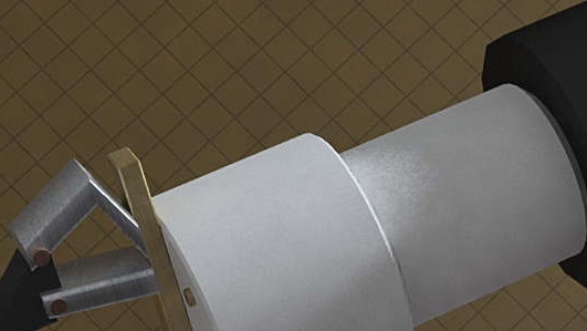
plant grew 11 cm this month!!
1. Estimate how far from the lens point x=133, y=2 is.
approx. 191.4 cm
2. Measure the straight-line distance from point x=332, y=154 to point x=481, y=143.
approx. 4.1 cm
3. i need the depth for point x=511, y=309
approx. 183.1 cm
